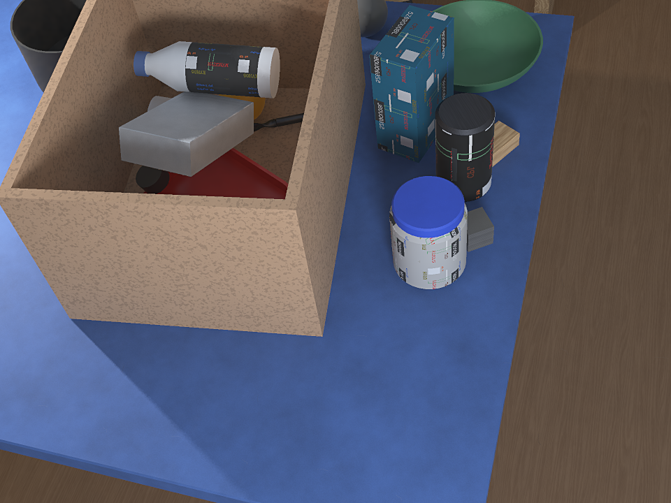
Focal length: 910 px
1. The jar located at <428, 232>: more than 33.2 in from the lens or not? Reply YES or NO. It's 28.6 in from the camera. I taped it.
NO.
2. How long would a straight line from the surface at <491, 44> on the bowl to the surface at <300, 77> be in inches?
8.1 in.
